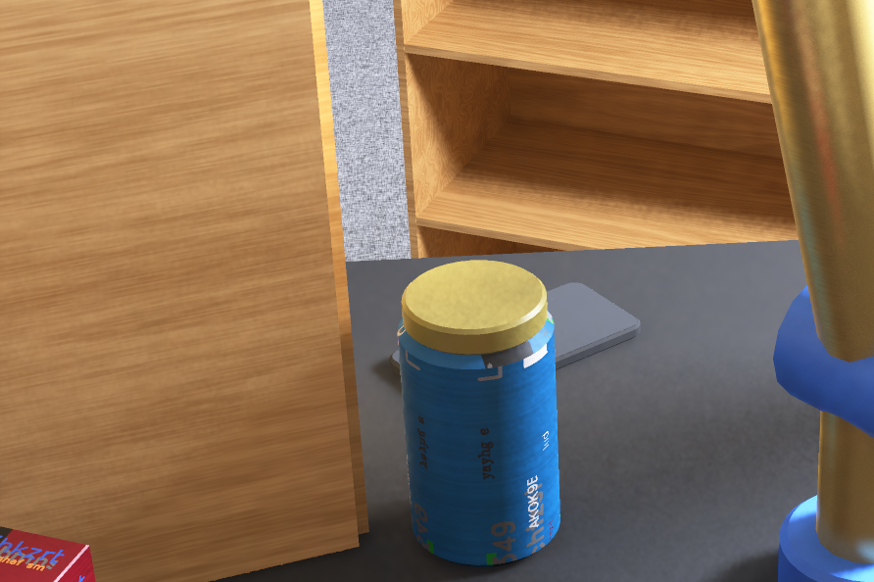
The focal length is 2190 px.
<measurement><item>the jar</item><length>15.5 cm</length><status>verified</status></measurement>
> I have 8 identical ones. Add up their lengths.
It works out to 124 cm.
